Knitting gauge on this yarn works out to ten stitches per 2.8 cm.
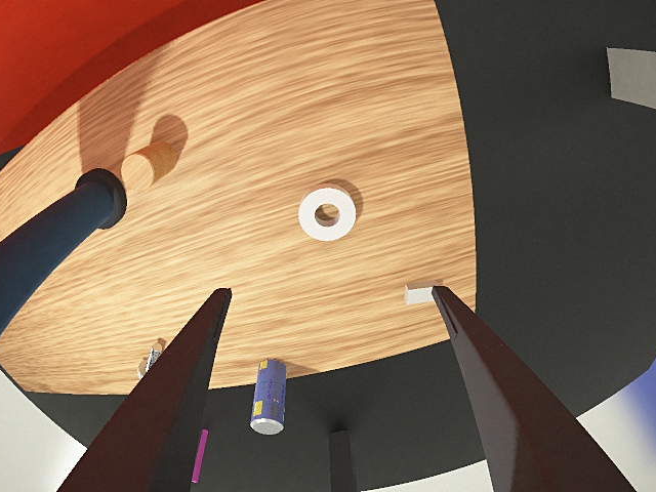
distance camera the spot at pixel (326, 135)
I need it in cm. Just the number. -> 35.3
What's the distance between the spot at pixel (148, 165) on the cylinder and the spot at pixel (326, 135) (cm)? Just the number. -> 20.8
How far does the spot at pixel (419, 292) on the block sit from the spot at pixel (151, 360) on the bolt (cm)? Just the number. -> 49.3
